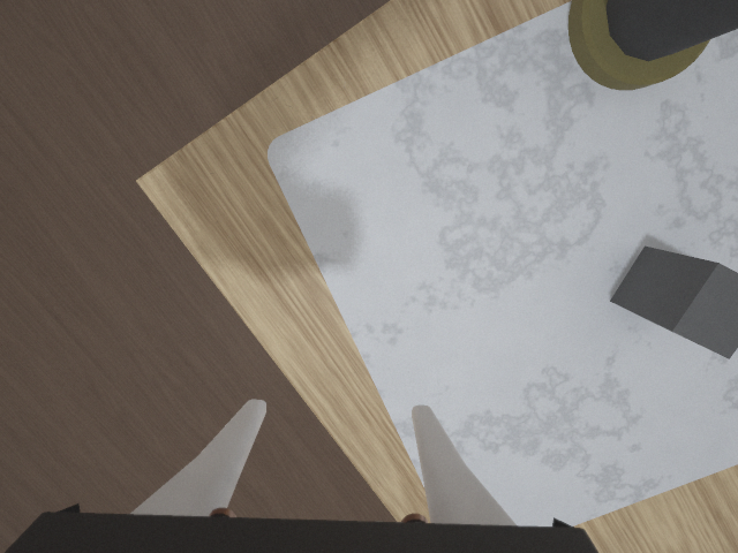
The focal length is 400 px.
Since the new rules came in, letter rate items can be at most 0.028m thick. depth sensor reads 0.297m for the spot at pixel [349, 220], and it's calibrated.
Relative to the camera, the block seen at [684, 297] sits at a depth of 0.257m.
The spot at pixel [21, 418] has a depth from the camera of 1.131m.
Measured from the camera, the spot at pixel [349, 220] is 0.297m away.
